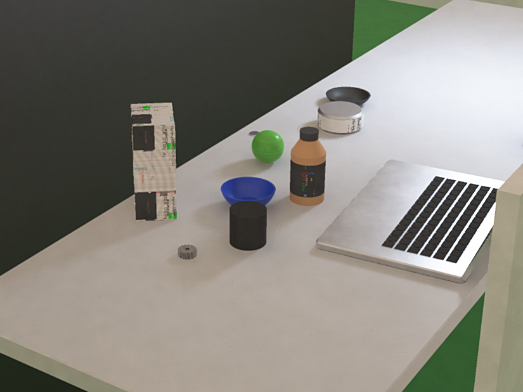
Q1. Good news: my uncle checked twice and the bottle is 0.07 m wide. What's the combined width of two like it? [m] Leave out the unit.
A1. 0.14

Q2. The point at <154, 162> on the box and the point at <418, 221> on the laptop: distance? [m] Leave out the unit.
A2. 0.52

